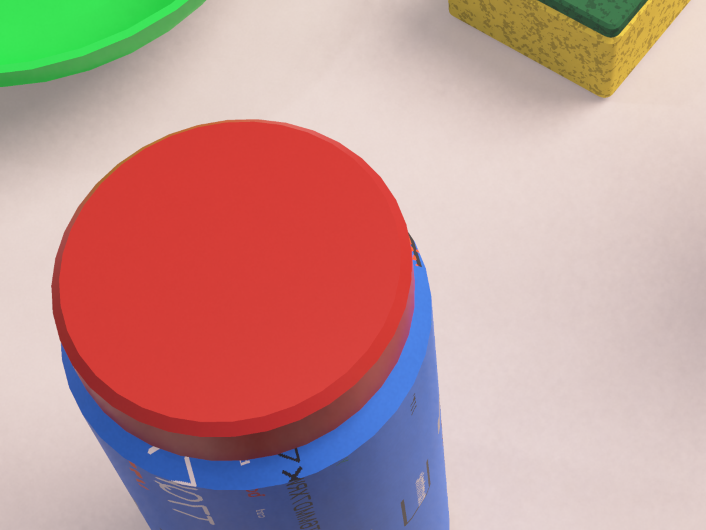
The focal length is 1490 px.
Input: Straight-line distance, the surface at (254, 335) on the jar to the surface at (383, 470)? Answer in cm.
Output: 4.6 cm
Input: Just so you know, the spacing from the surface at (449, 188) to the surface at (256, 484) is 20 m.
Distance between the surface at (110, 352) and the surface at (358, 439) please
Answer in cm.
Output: 4.8 cm
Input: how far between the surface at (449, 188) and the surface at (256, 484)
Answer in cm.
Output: About 20.2 cm, going by the photo. Is 20 m a typo?
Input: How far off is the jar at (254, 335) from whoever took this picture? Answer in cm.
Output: 26.7 cm
